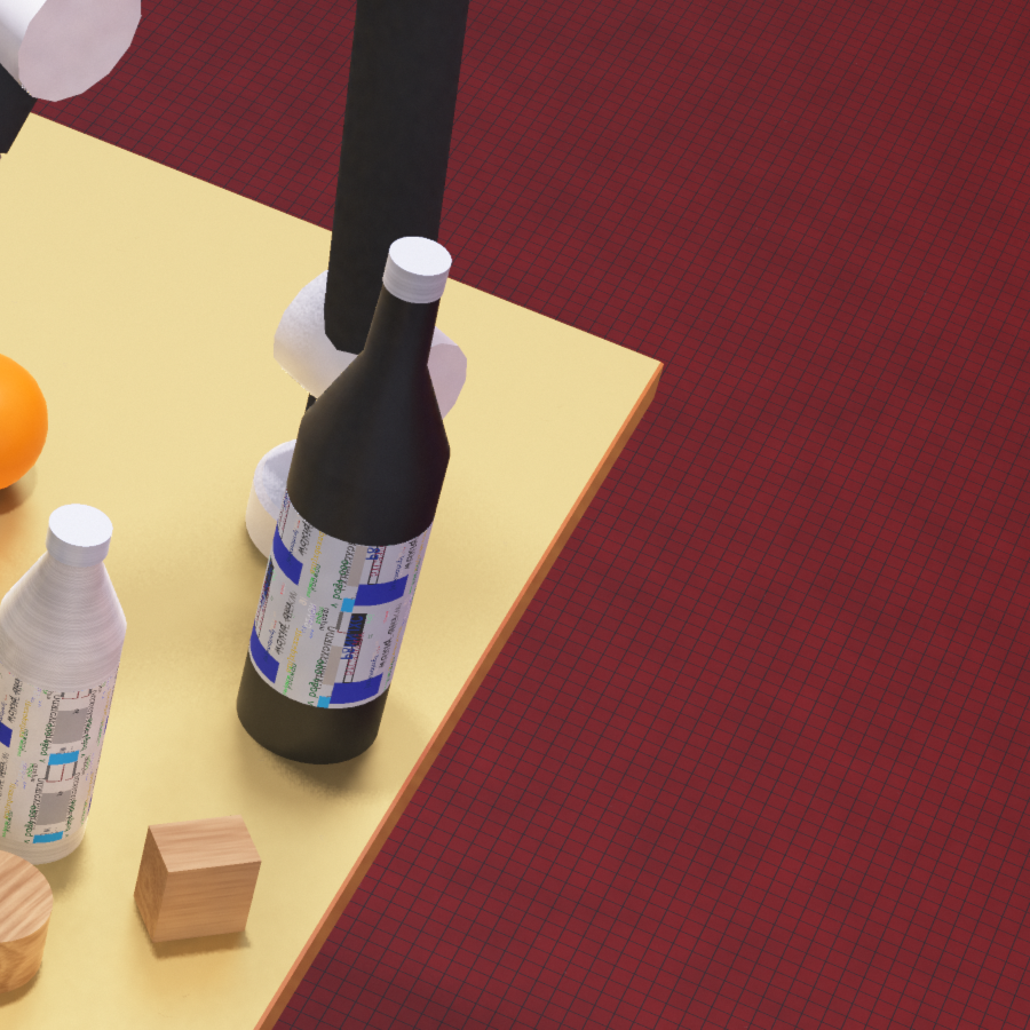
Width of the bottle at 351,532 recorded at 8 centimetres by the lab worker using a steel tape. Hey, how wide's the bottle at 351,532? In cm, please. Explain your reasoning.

Physical size ≈ 8.0 cm (as stated)
No estimate is needed, so the answer is 8.0 cm.
